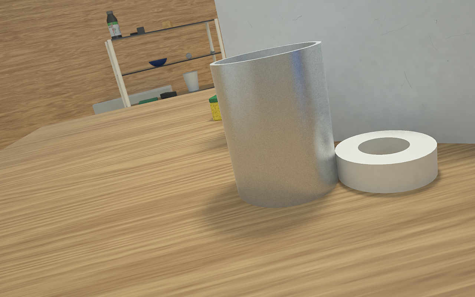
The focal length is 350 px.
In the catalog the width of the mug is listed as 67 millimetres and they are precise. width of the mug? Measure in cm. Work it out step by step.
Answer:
Physical size ≈ 6.7 cm (as stated)
So the width is 6.7 cm.
